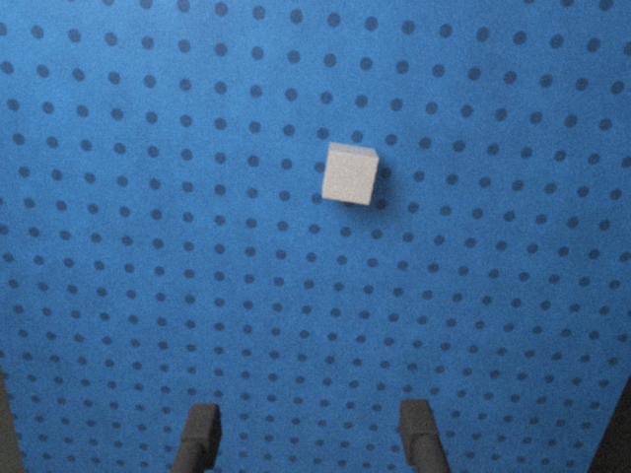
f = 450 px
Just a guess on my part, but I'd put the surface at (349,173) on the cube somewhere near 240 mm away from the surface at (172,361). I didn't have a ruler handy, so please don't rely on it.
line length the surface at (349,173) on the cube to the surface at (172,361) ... 327 mm.
